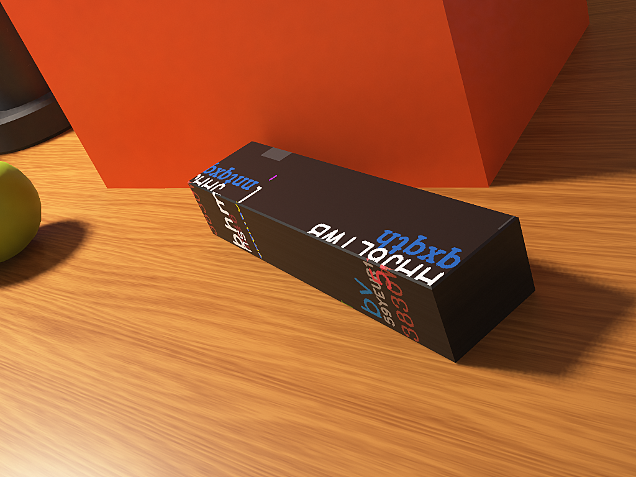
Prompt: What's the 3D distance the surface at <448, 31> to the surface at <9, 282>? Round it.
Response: Around 31cm.

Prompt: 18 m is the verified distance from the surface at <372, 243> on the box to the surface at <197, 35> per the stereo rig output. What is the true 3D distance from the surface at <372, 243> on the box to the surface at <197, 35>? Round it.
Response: That 18 m doesn't fit this picture. I'd estimate 18cm.

